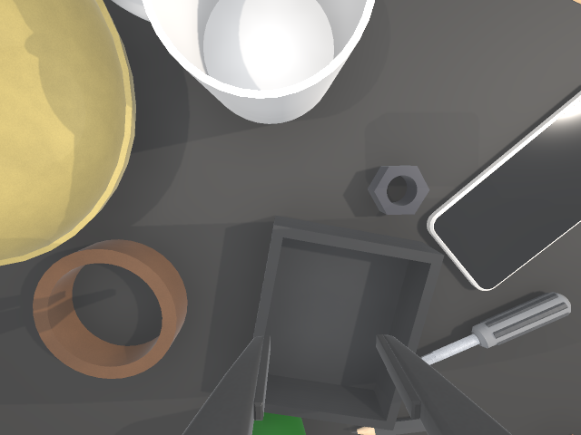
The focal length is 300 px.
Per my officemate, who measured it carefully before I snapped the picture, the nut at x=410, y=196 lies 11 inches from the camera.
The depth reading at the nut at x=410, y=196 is 11 inches.
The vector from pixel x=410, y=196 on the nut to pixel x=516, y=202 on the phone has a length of 4 inches.
